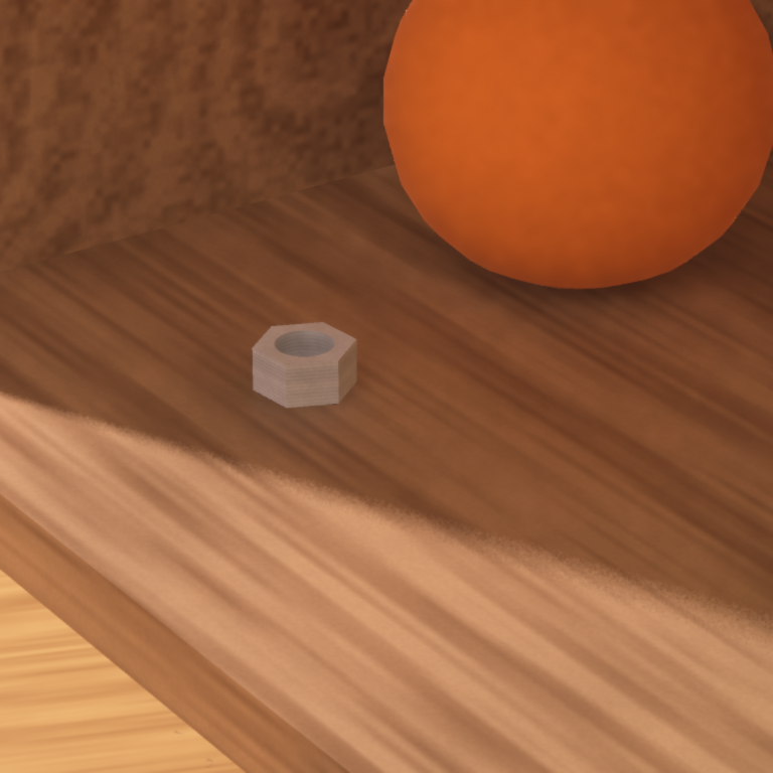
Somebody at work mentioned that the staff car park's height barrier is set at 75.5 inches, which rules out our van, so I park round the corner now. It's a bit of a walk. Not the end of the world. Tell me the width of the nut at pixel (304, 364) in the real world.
0.7 inches.
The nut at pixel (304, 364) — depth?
25.6 inches.
